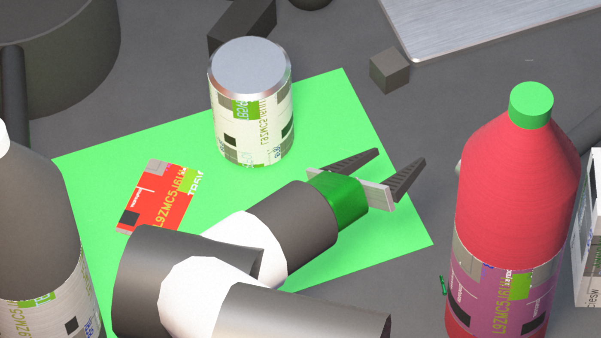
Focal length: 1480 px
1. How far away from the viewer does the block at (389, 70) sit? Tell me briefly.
It's about 140.6 cm away.
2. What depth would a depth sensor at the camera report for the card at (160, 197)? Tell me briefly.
The camera is 136.1 cm from the card at (160, 197).
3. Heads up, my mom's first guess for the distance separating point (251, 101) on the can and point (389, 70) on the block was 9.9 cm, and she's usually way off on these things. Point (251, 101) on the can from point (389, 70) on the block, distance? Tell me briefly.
~17.5 cm
